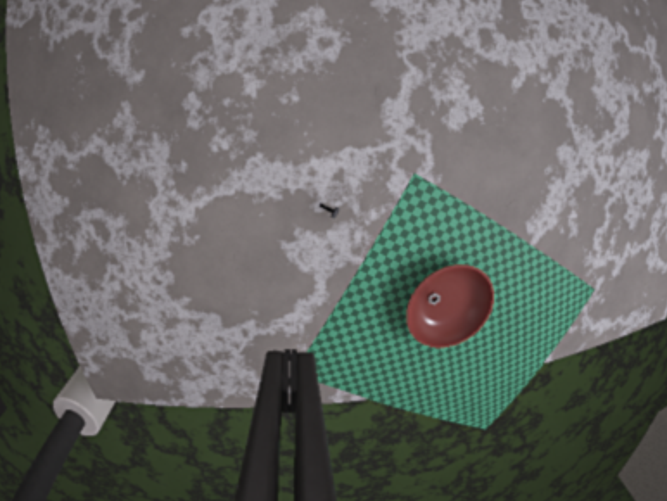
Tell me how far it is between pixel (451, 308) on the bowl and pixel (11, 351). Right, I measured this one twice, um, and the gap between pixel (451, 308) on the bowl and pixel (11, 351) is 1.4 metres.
1.4 metres
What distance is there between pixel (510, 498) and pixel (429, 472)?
Straight line: 0.7 metres.
